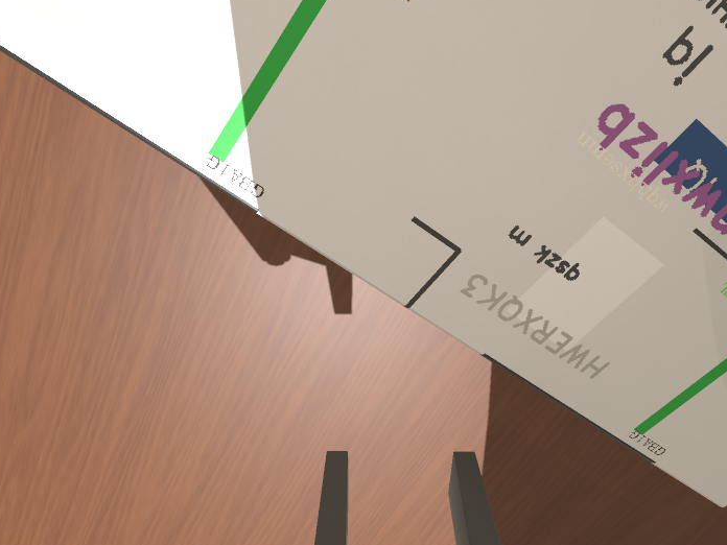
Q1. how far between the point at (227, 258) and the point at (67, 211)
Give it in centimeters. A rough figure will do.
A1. About 5 cm.

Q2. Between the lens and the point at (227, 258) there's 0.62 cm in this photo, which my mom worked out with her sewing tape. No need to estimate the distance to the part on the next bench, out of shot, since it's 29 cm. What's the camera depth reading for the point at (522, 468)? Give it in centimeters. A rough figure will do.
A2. About 21 cm.

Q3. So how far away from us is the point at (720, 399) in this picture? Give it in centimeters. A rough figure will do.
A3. About 13 cm.

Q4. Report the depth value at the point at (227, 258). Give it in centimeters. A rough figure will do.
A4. That 0.62 cm doesn't fit this picture. I'd estimate 17 cm.

